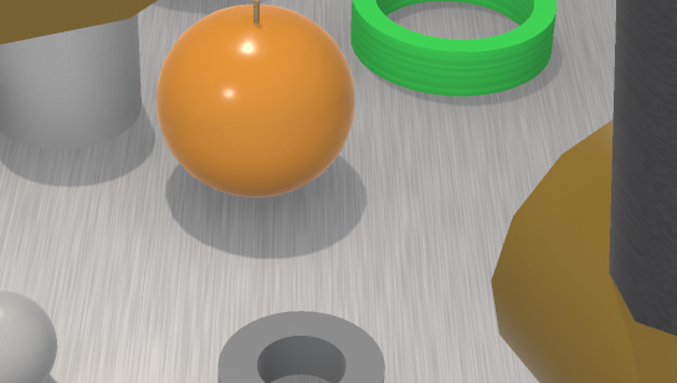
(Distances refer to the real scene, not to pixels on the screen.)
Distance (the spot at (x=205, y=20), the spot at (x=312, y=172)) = 7.6 centimeters
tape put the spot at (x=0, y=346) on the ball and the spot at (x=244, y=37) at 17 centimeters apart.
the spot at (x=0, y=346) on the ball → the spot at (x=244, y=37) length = 17 centimeters
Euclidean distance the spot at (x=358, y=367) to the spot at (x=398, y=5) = 29.4 centimeters
